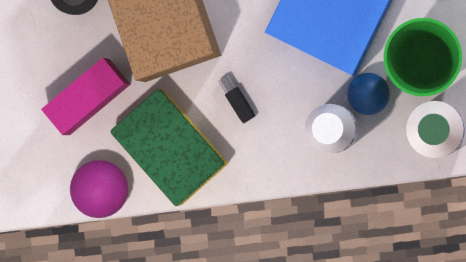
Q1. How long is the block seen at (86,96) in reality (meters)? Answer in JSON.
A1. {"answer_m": 0.08}

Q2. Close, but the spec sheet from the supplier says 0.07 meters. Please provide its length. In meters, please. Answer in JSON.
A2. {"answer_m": 0.07}

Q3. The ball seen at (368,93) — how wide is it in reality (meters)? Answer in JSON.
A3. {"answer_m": 0.03}

